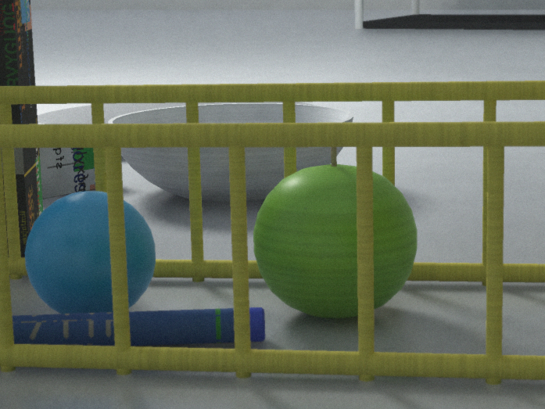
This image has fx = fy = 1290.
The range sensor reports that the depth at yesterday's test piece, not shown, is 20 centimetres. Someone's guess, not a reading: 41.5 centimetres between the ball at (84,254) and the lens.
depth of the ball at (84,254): 53.7 centimetres
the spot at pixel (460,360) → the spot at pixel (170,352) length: 10.8 centimetres
